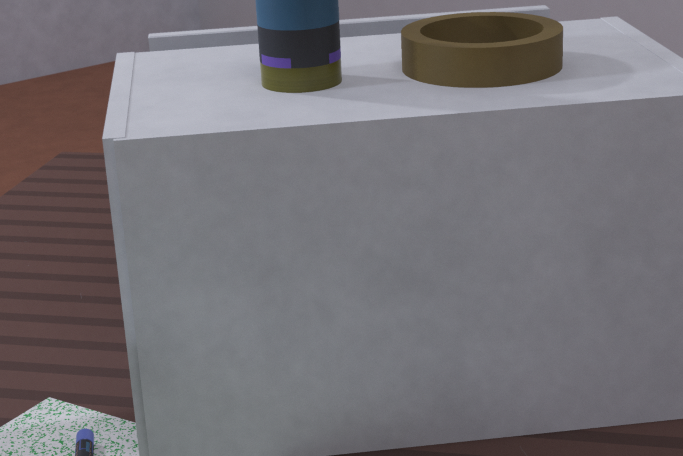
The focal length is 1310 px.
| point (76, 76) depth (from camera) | 4381 mm. |
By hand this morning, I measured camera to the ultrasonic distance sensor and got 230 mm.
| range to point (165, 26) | 4650 mm. |
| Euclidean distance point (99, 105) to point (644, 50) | 3330 mm. |
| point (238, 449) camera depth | 781 mm. |
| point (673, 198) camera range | 757 mm. |
